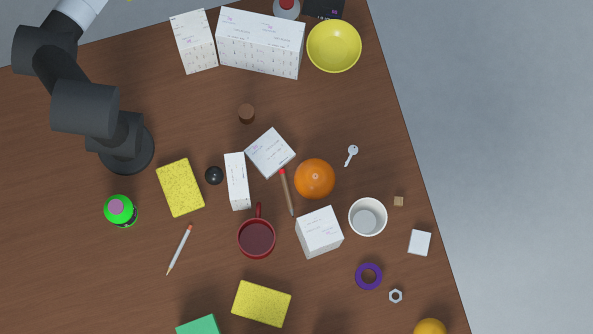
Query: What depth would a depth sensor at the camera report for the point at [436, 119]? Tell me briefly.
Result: The point at [436, 119] is at a depth of 2.99m.
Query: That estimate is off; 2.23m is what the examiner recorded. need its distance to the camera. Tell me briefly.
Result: The camera is separated from the point at [436, 119] by 2.23m.
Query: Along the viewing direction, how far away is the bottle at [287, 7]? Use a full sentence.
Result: Relative to the camera, the bottle at [287, 7] sits at a depth of 1.67m.
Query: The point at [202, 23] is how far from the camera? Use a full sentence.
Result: The z-distance from the camera to the point at [202, 23] is 1.61m.
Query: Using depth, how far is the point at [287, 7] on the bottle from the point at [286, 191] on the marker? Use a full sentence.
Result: Between the point at [287, 7] on the bottle and the point at [286, 191] on the marker, the distance is 0.28m.
